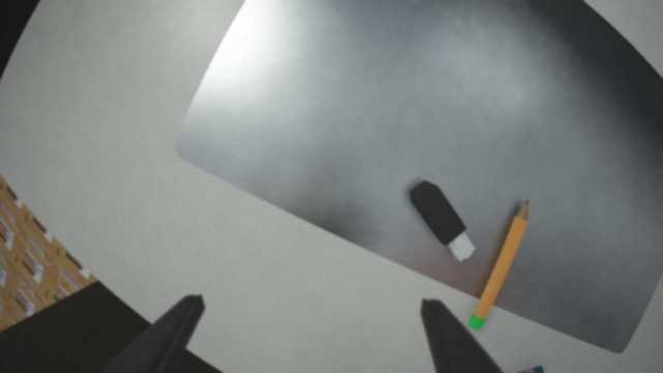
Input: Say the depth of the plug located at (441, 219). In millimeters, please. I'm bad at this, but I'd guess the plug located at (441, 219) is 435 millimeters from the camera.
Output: 181
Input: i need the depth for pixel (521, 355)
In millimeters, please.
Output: 201
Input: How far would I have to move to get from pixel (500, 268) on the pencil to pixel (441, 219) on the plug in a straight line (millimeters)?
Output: 55
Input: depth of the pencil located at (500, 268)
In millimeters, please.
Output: 187
